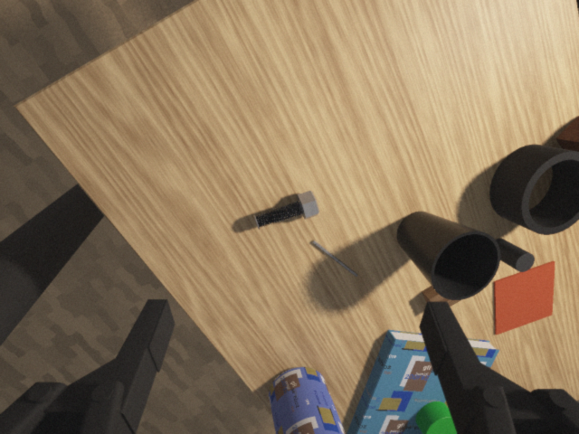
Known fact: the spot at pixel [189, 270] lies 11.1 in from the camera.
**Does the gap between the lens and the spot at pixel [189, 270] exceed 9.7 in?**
Yes.

